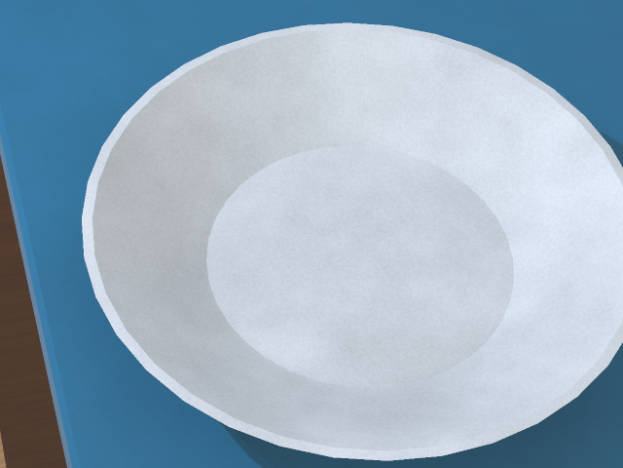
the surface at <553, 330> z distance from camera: 46.7 cm.
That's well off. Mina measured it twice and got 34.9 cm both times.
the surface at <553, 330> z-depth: 34.9 cm.
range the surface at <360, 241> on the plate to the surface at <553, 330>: 4.9 cm.
